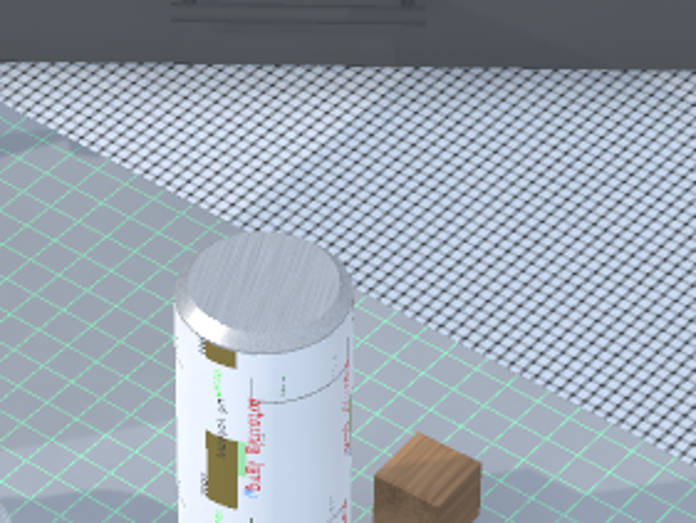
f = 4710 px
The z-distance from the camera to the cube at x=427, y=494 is 4.9 feet.
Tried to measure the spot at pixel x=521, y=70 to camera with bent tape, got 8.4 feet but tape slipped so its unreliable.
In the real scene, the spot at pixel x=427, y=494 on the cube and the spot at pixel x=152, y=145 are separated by 4.1 feet, point to point.
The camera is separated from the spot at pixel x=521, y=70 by 9.1 feet.
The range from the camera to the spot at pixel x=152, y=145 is 8.9 feet.
